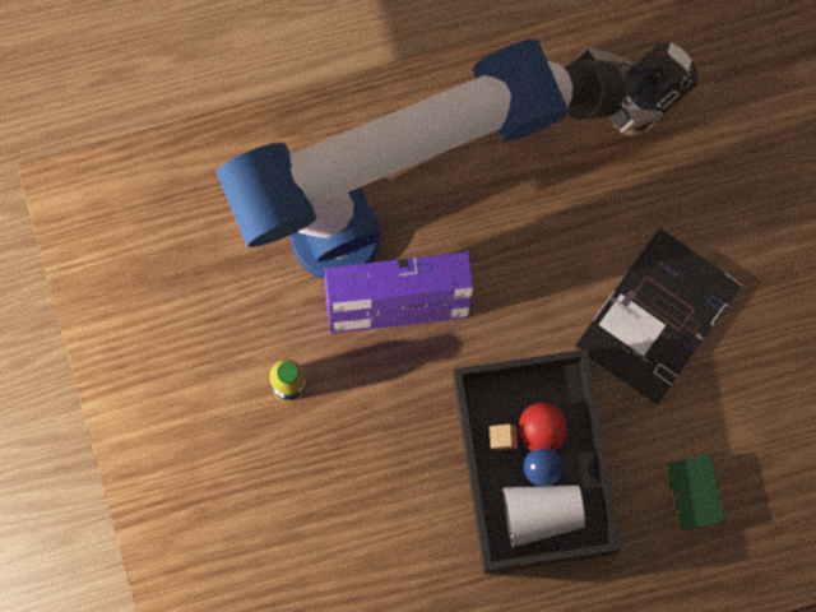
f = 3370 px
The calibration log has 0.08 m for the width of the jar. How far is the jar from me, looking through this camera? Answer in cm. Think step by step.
Actual span = 8.0 cm (your figure)
Edges: (637, 60), (675, 103)
Apparent span = √((675 − 637)² + (103 − 60)²) = 57 px
Depth = focal length × actual span / apparent span = 3370 × 8.0 / 57 = 473.0 cm
